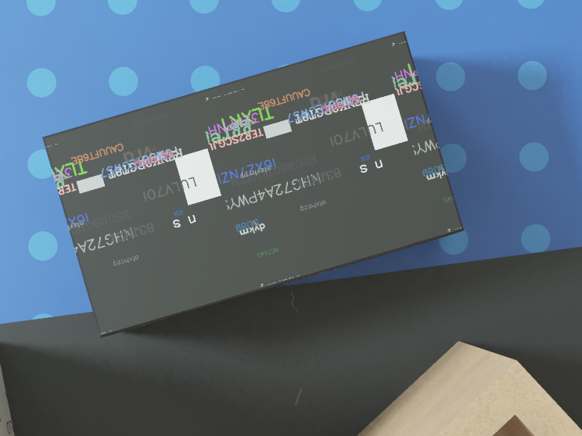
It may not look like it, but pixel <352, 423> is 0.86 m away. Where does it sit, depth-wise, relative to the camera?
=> 0.86 m.
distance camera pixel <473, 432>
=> 0.636 m.
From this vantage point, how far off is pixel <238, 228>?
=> 0.776 m.
